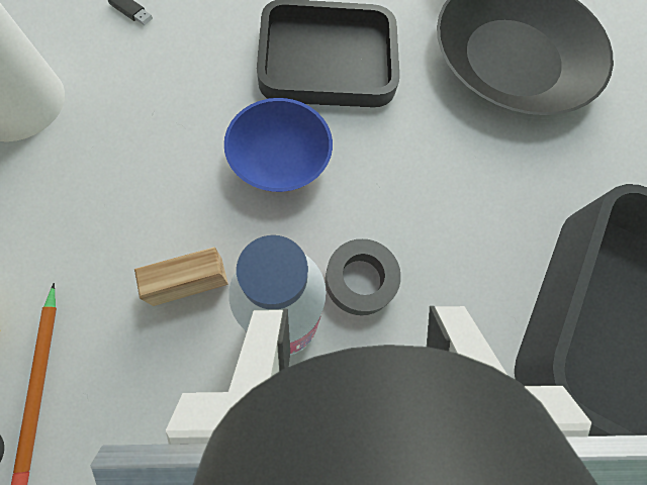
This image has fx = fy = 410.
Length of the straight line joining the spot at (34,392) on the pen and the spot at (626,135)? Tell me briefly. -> About 53.5cm.
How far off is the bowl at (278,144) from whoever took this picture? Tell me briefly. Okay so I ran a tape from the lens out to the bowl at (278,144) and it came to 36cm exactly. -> From what you told me, 36cm.
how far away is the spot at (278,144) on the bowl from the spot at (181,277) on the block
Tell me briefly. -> Straight line: 14.5cm.
